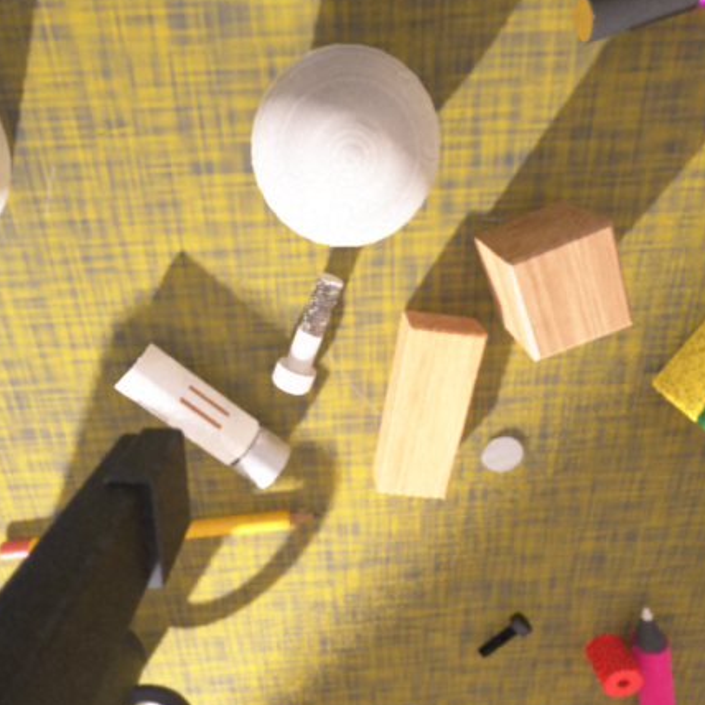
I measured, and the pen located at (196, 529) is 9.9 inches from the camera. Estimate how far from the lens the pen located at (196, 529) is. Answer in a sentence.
The stated value is 9.9 inches.
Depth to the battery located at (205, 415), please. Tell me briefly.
Depth: 8.5 inches.
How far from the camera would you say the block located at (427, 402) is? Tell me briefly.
Depth: 8.6 inches.
